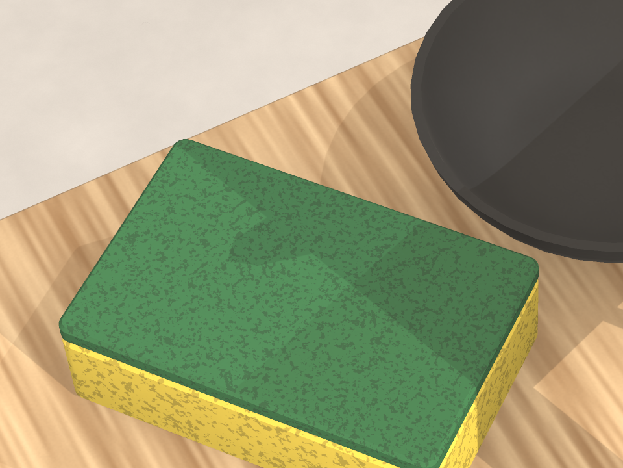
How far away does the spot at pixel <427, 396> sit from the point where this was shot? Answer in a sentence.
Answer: The camera is separated from the spot at pixel <427, 396> by 0.631 meters.
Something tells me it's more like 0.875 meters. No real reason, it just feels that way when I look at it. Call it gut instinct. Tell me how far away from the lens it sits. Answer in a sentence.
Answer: In camera coordinates, the spot at pixel <427, 396> has a depth of 0.631 meters.
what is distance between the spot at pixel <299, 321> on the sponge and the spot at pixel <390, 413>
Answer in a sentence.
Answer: The distance from the spot at pixel <299, 321> on the sponge to the spot at pixel <390, 413> is 0.038 meters.
